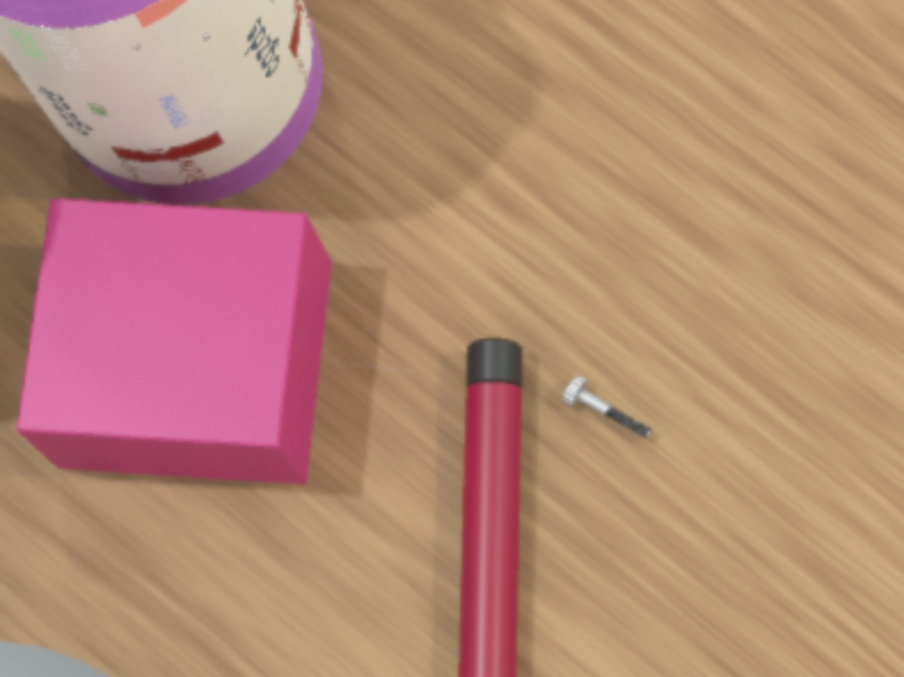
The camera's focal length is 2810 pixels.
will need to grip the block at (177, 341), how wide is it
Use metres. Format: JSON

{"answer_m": 0.064}

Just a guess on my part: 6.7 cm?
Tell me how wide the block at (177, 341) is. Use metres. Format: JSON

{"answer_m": 0.064}

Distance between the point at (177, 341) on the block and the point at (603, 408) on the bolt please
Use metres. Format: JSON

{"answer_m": 0.097}

